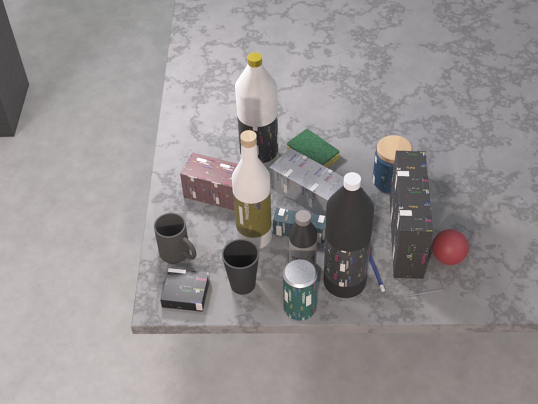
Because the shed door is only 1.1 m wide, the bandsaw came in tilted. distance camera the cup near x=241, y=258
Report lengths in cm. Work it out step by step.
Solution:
Real size: about 11.5 cm
Edges: (240, 239), (240, 294)
Size in pixels = 294 - 239 = 55 px
Focal length: about 850 px
Depth = focal length * real size / size in pixels = 850 * 11.5 / 55 = 177.7 cm
